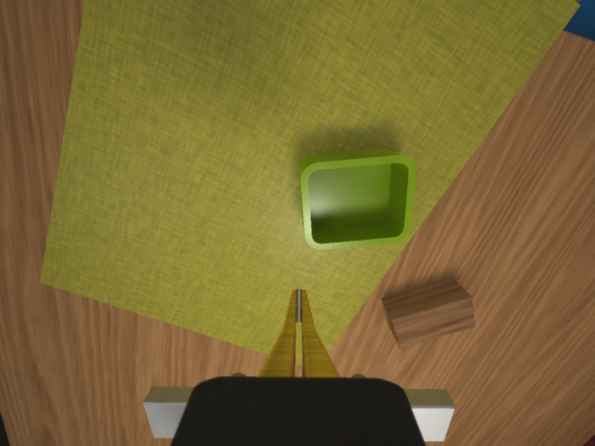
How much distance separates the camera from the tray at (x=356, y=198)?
Roughly 289 mm.
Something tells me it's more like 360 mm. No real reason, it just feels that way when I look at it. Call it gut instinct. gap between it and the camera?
Roughly 289 mm.
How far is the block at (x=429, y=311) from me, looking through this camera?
Roughly 307 mm.
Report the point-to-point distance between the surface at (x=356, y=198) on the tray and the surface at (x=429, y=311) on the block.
Roughly 160 mm.
